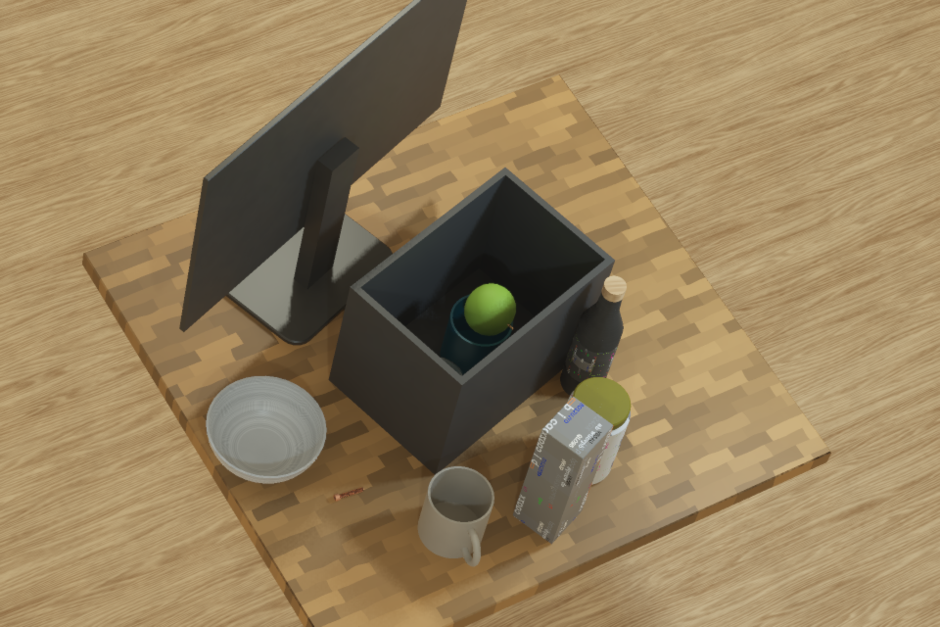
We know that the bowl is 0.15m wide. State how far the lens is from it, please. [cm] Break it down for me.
True size: about 15.0 cm (your figure)
Edges: (207, 430), (325, 430)
Size in pixels = 325 - 207 = 118 px
Focal length: about 3170 px
Distance = focal length * true size / size in pixels = 3170 * 15.0 / 118 = 403.0 cm
